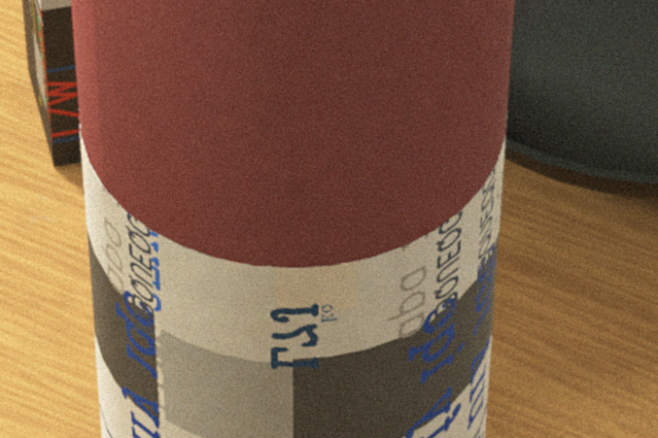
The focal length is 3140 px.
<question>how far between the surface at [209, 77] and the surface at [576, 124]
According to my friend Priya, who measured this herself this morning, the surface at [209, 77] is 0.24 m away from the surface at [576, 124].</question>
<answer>I get 0.24 m.</answer>
